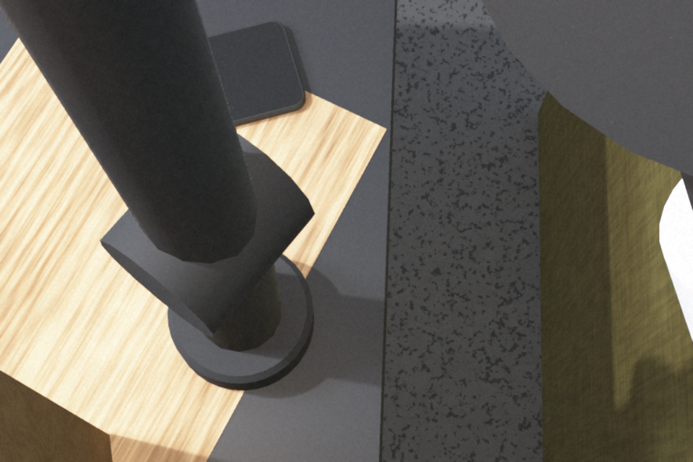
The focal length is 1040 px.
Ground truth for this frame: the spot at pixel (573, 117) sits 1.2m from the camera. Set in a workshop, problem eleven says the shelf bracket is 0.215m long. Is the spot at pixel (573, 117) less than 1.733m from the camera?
yes
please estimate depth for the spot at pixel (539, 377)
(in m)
1.327m
